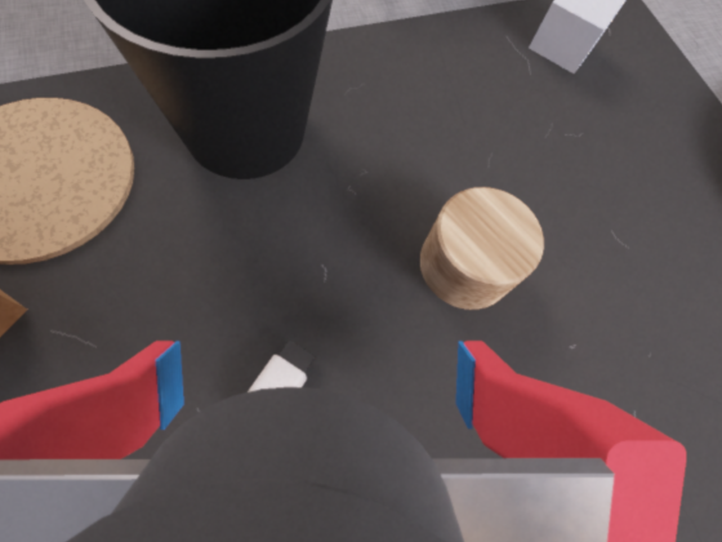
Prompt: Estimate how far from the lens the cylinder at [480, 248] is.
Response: 0.186 metres.

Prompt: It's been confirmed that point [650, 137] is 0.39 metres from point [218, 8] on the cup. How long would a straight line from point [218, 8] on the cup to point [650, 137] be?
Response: 0.39 metres.

